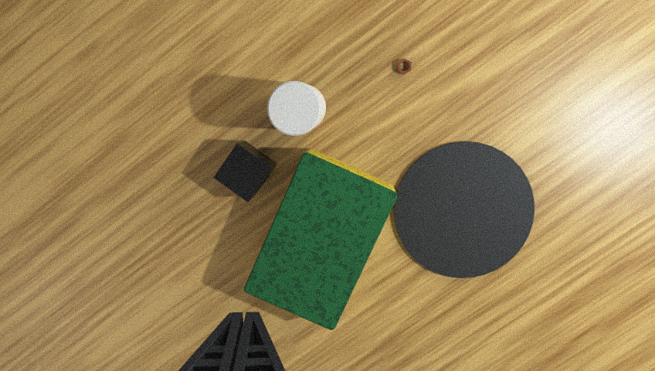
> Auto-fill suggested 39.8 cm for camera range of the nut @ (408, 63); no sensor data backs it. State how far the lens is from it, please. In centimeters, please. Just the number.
39.3
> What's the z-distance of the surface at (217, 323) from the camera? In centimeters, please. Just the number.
43.4
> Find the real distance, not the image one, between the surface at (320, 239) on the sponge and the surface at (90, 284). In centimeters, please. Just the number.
19.3
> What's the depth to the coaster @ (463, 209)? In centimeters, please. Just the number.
40.8
